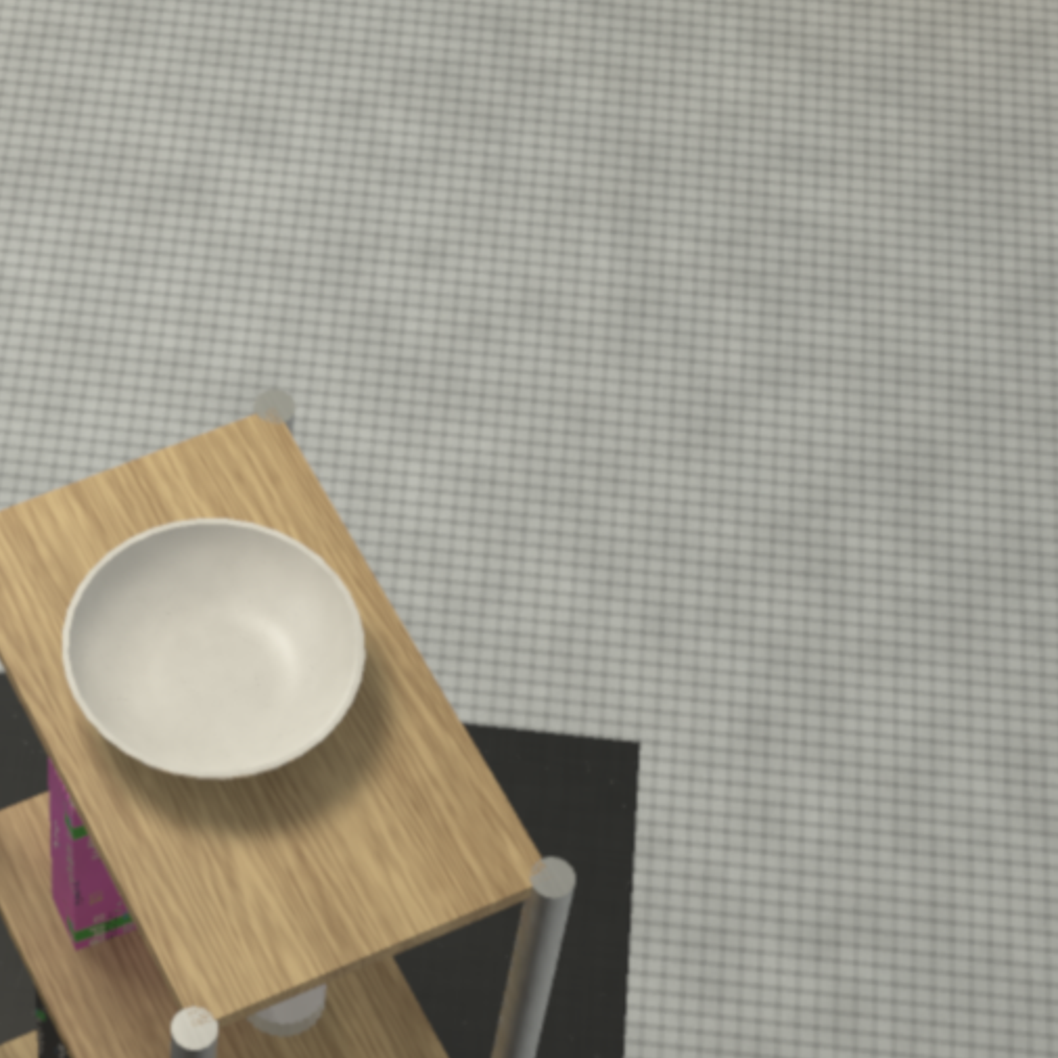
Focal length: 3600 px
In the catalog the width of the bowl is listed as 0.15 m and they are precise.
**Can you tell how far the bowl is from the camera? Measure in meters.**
The camera is 1.83 m from the bowl.

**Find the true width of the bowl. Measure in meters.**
From what you told me, 0.15 m.

